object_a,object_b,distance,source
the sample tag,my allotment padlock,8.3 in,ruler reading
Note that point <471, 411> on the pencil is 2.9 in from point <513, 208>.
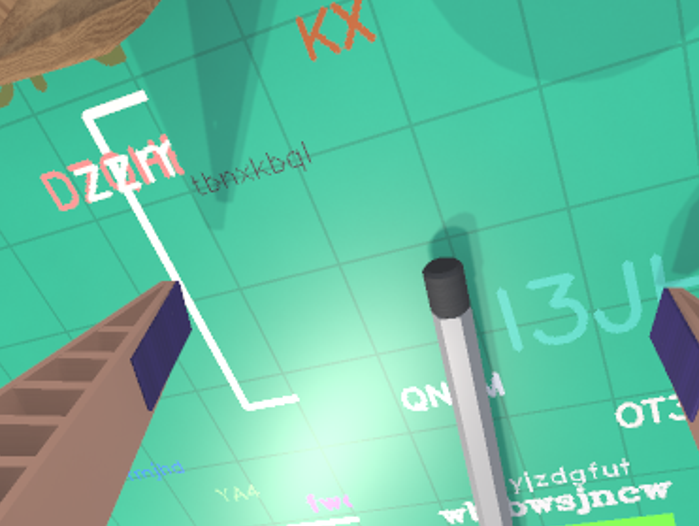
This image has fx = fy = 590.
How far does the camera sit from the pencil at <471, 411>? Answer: About 8 in.
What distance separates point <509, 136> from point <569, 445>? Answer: About 4.8 in.
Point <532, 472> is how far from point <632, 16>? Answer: About 6.6 in.
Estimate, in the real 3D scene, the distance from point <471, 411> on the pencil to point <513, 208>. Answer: 2.9 in.
